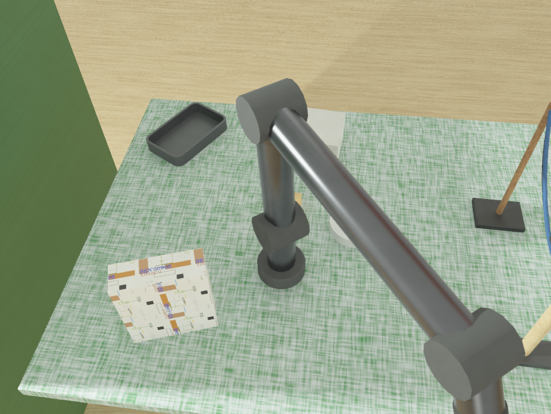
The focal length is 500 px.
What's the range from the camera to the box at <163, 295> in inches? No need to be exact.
roughly 33 in
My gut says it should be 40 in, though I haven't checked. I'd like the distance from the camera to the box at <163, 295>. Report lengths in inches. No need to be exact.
roughly 33 in
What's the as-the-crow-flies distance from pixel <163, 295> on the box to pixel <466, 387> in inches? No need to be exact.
roughly 20 in
